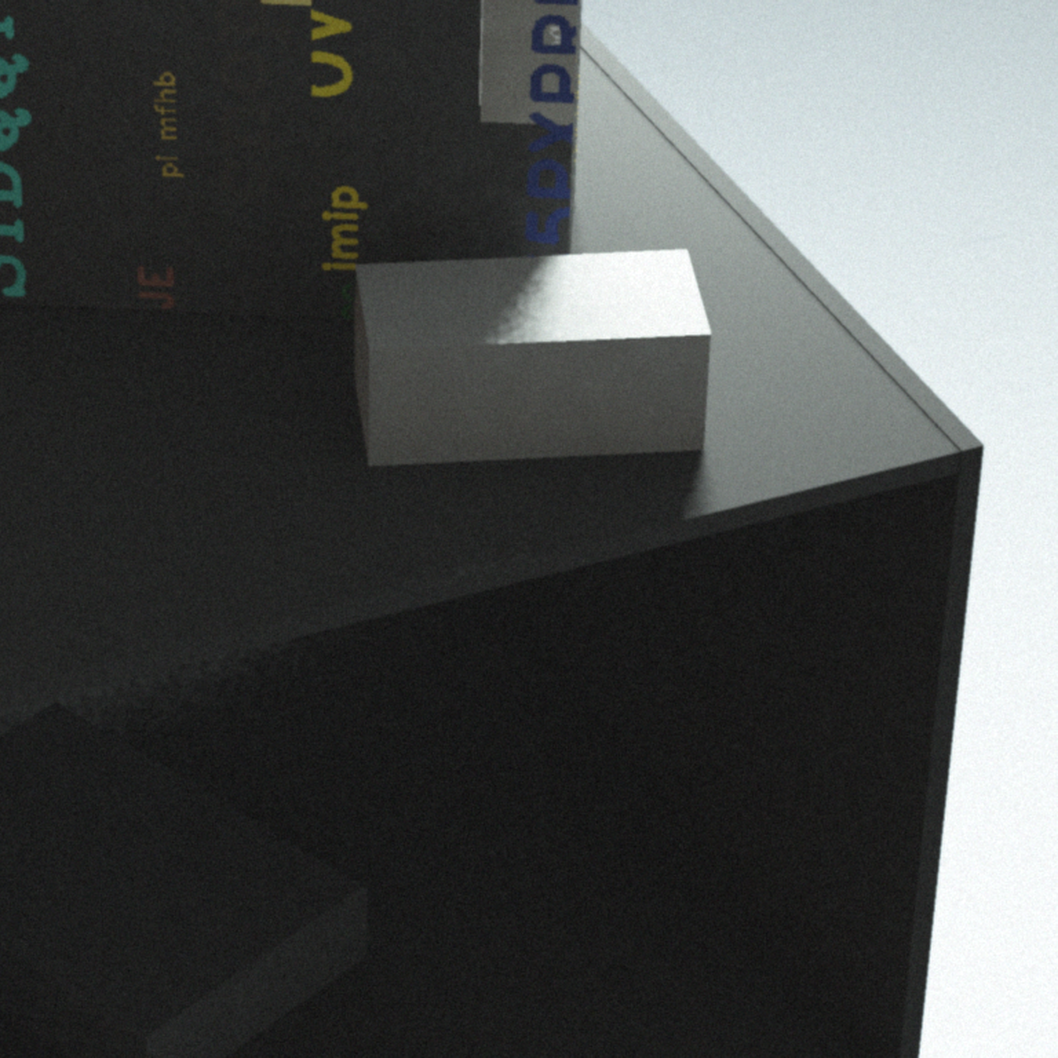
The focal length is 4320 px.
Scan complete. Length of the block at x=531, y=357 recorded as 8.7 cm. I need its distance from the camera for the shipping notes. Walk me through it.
Real size: about 8.7 cm (as stated)
Opposite edges: (356, 365), (708, 349)
Size in pixels = sqrt((708 - 356)^2 + (365 - 349)^2) = 352 px
Depth = focal length * real size / size in pixels = 4320 * 8.7 / 352 = 106.8 cm
